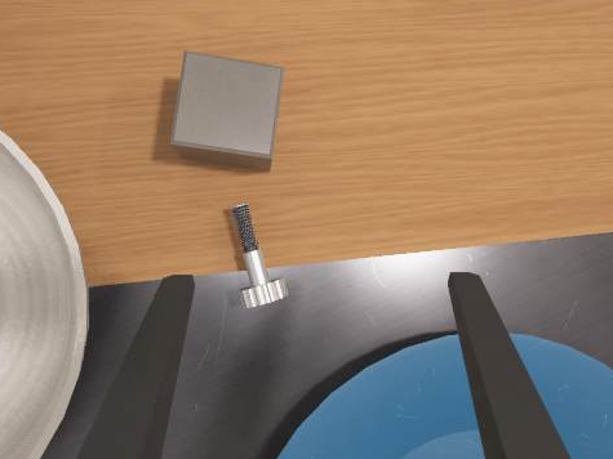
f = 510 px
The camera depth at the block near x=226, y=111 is 7 in.
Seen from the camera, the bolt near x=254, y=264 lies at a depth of 8 in.
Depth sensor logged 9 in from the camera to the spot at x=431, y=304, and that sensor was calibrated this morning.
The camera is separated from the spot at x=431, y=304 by 9 in.
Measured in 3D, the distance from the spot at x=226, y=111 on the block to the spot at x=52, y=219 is 3 in.
